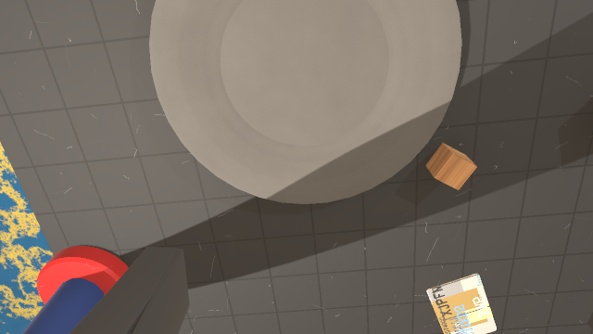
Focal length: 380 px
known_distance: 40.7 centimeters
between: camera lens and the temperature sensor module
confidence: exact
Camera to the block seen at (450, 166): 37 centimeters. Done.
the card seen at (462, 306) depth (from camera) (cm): 48.4
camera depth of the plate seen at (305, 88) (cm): 36.4
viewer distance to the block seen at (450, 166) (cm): 37
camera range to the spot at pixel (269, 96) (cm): 36.8
